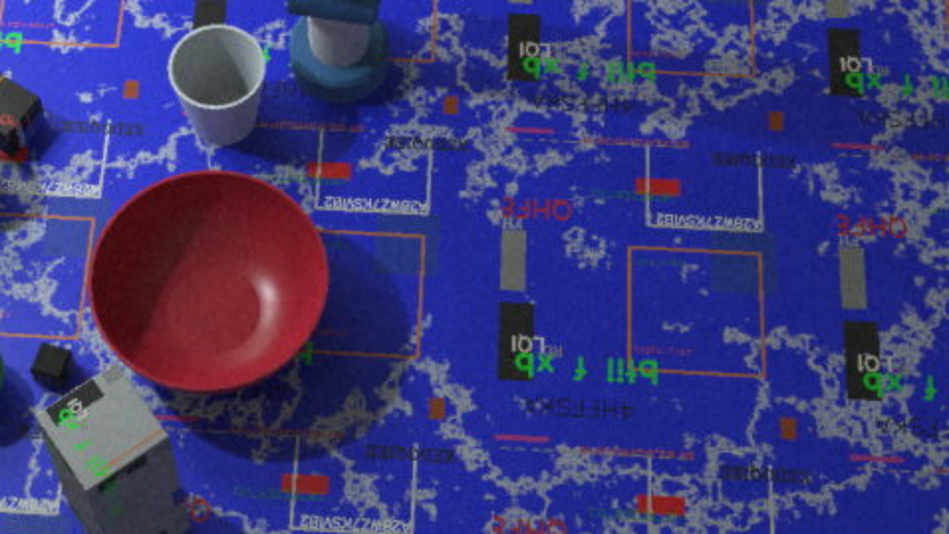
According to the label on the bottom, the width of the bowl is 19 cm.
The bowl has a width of 19 cm.
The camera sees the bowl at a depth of 179 cm.
